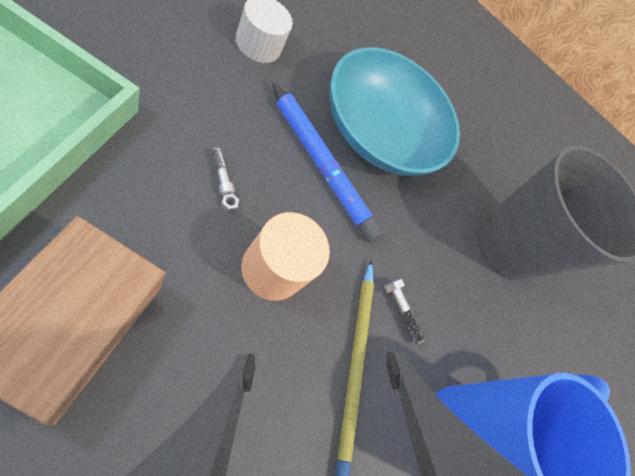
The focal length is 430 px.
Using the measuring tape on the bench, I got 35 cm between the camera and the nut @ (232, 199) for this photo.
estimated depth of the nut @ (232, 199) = 35 cm
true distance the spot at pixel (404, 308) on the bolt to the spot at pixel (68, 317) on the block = 24.6 cm
